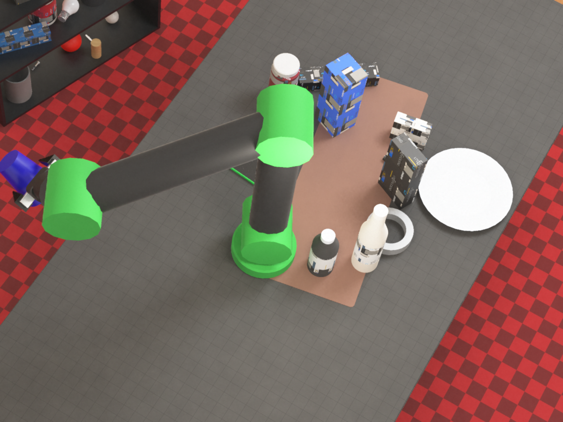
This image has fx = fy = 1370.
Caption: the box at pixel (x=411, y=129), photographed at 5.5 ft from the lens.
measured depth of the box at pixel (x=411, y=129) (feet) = 5.5
